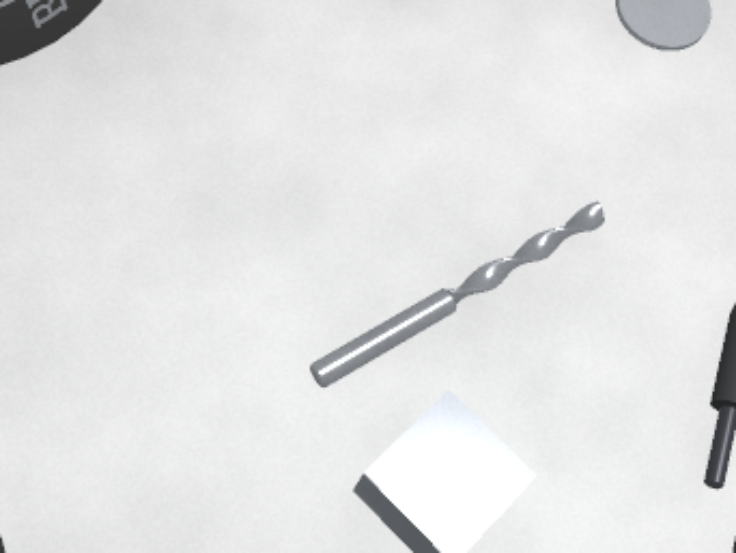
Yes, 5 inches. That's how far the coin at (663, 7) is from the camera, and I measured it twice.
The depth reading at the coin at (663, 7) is 5 inches.
